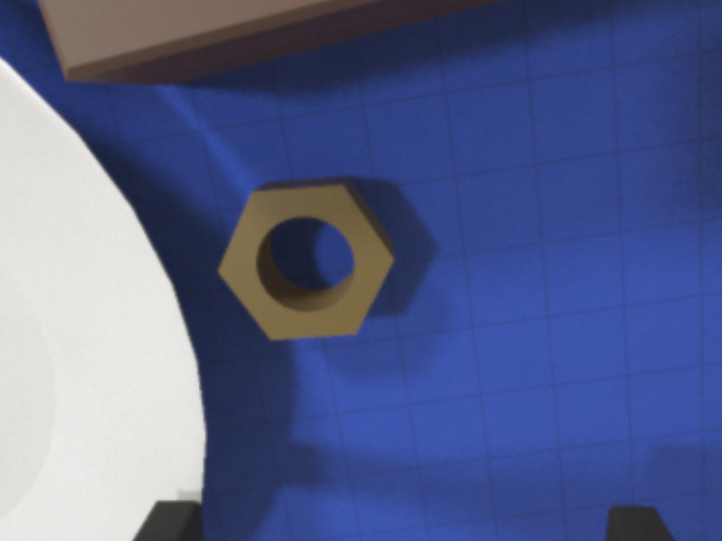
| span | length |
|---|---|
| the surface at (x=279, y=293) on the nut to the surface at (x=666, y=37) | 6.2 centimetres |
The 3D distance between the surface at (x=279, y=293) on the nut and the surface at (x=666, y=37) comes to 6.2 centimetres.
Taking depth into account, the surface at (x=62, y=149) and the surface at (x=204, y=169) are 2 centimetres apart.
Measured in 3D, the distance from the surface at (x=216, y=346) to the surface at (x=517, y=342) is 4.6 centimetres.
